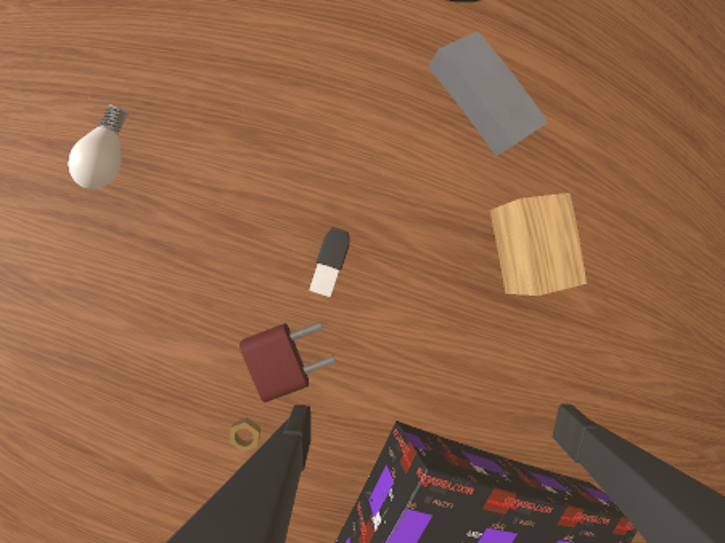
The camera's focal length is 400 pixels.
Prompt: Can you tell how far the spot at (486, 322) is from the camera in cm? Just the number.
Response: 22.7

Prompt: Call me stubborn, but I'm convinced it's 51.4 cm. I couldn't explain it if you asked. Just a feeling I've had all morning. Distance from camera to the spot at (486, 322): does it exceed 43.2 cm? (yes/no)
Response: No

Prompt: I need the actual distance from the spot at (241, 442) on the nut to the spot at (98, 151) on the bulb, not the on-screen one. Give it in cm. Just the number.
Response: 17.9

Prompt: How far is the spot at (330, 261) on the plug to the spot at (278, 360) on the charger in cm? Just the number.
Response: 5.7

